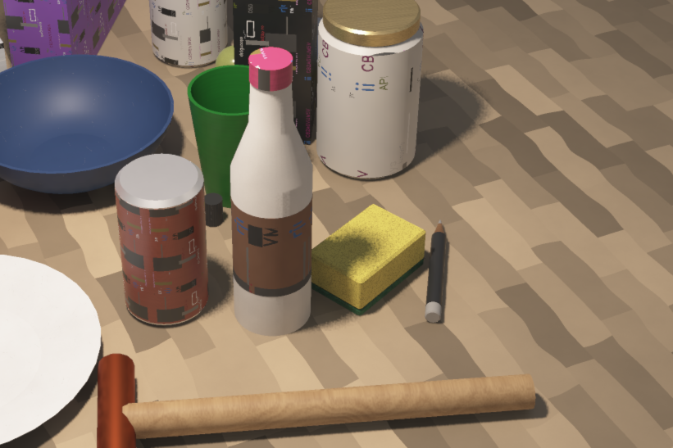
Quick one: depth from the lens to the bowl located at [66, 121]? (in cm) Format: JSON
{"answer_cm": 125}
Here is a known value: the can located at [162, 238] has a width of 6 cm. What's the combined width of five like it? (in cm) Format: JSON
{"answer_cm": 30}
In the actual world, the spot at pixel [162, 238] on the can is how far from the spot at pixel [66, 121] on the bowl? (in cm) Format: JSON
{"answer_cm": 29}
